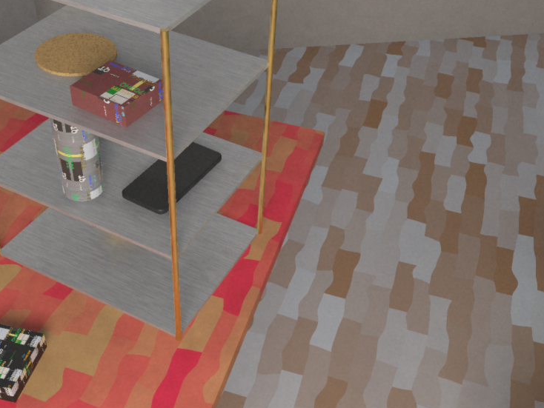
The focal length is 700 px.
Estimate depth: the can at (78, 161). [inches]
About 33.9 inches.
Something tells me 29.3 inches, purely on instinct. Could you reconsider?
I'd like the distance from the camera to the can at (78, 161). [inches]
About 33.9 inches.
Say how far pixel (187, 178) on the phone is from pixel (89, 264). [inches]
About 8.5 inches.
